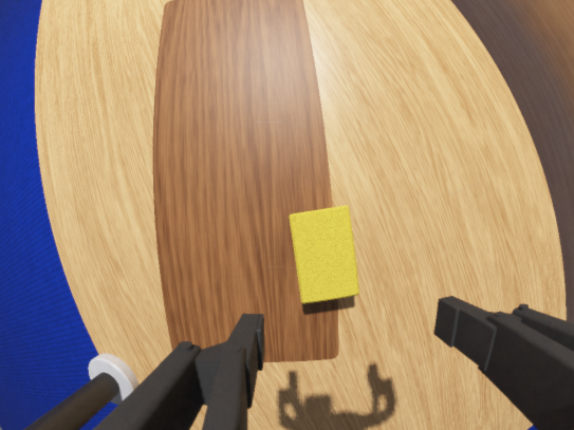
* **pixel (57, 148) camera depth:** 32.1 cm
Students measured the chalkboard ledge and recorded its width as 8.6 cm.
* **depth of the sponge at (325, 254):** 26.6 cm
